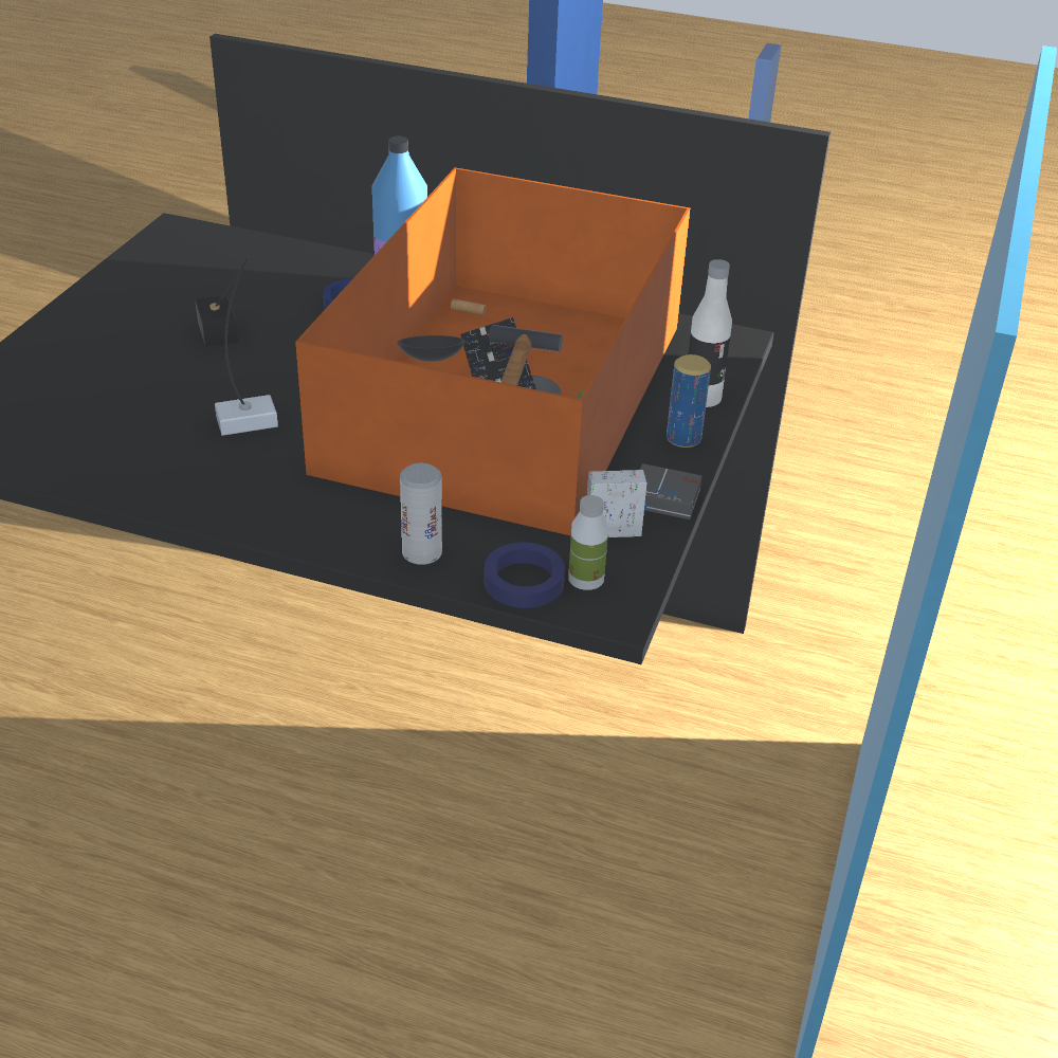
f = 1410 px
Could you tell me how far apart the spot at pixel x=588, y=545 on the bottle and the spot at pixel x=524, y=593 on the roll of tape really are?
about 0.1m
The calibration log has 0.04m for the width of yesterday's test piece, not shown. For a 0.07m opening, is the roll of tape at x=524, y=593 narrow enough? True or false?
false
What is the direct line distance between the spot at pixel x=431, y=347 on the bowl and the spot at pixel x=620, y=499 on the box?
about 0.49m
